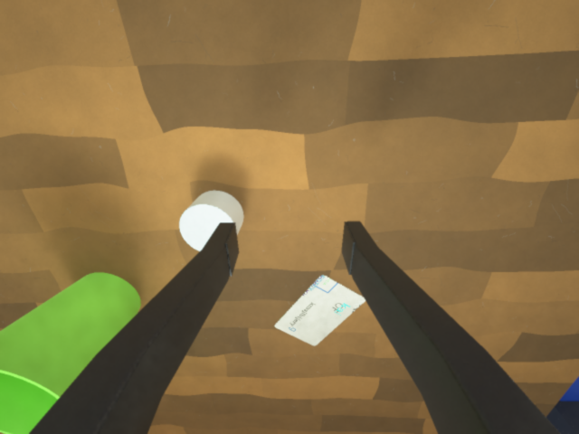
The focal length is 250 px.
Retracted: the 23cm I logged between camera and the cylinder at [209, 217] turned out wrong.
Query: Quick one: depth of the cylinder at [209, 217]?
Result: Roughly 17.8cm.
